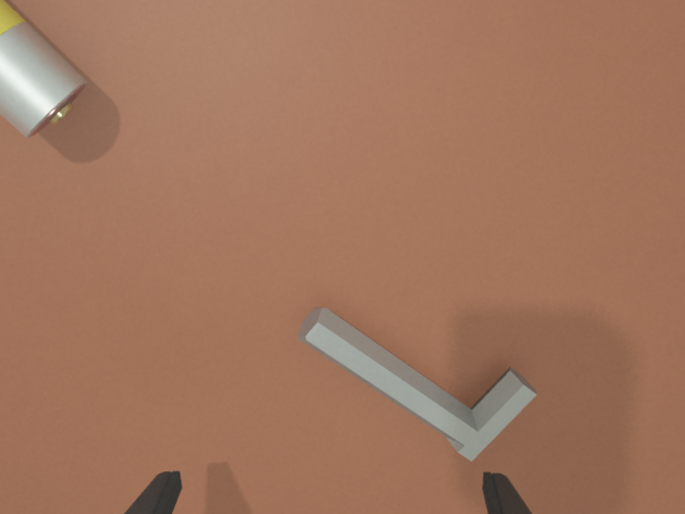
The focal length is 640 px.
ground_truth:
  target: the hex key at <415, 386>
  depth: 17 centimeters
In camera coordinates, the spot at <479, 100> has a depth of 15 centimeters.
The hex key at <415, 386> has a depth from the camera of 17 centimeters.
